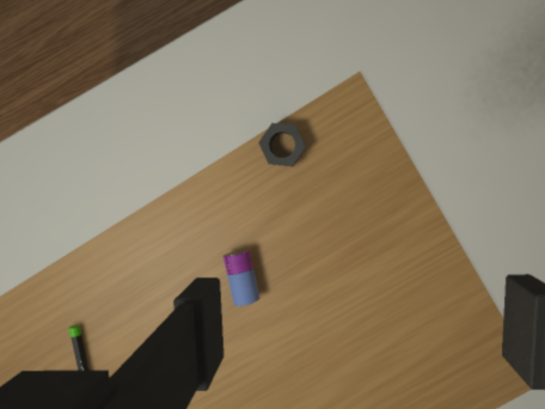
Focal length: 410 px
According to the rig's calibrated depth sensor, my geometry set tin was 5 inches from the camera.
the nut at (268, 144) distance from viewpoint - 15 inches.
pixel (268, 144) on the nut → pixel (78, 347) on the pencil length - 11 inches.
